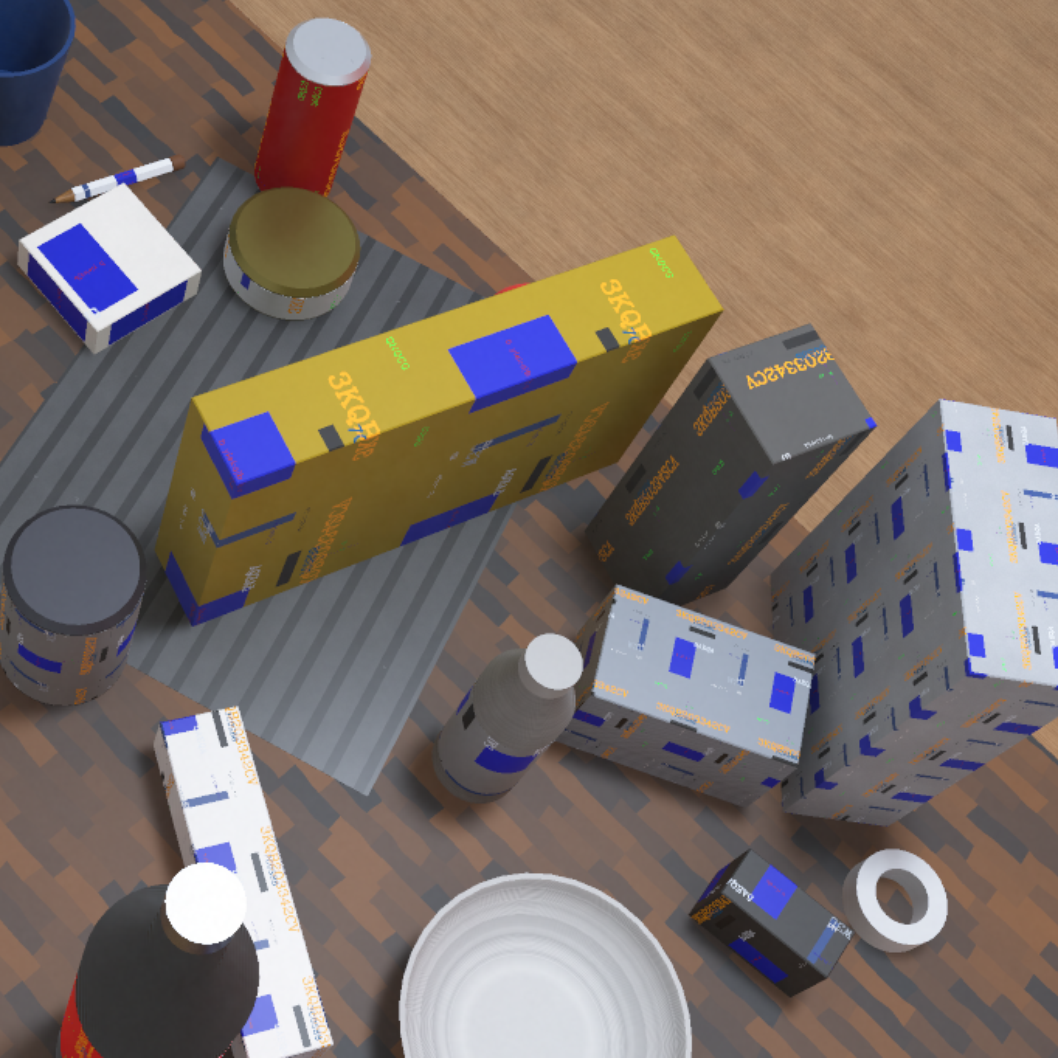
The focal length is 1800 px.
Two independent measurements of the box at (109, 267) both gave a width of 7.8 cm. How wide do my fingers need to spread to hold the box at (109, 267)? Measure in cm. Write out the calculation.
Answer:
Physical size ≈ 7.8 cm (given)
Answer: 7.8 cm
